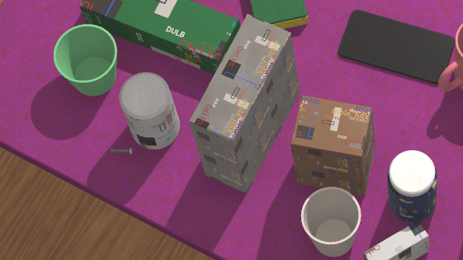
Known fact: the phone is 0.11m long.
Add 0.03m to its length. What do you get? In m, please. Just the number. 0.14
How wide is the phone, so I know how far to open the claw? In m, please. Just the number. 0.05
